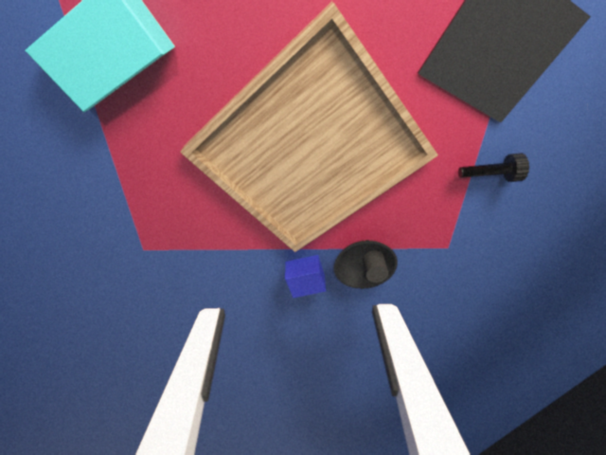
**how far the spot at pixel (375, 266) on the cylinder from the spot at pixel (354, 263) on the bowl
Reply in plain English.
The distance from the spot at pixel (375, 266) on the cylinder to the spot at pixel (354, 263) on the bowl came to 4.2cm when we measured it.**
It comes to 4.2cm.

